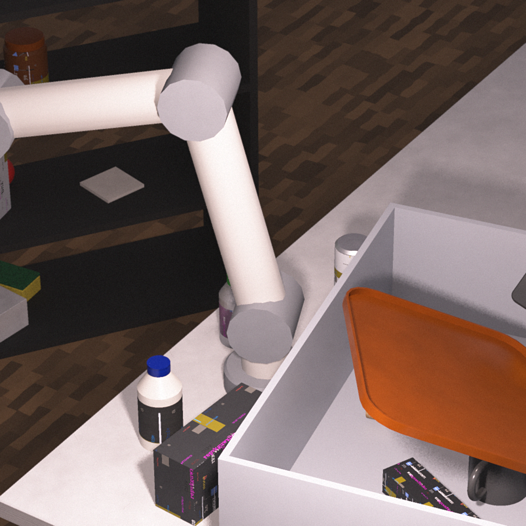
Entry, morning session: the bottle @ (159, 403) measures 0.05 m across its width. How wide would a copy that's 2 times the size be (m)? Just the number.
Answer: 0.1
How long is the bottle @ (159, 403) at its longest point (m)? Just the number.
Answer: 0.1
